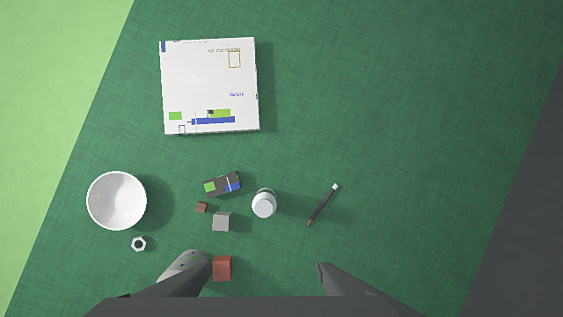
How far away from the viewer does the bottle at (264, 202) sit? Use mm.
The depth is 410 mm.
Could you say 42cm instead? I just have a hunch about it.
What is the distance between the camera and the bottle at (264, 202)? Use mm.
Looks like 410 mm.
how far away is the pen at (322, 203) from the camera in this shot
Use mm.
That's 502 mm.
